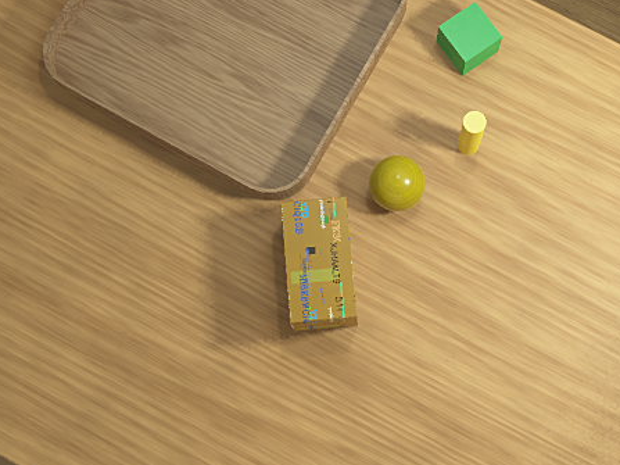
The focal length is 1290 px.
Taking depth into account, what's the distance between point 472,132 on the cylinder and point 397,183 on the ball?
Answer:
9 cm
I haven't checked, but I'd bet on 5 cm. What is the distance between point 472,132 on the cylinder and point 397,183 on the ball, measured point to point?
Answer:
9 cm
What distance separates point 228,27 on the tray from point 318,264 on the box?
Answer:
29 cm
